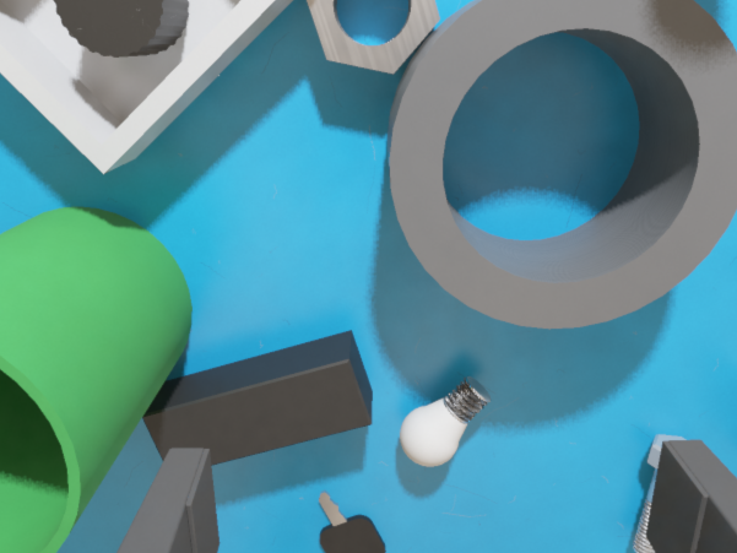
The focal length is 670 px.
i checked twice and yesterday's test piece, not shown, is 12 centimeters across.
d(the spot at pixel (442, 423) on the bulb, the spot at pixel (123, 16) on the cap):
18.3 centimeters
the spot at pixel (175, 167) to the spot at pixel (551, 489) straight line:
21 centimeters
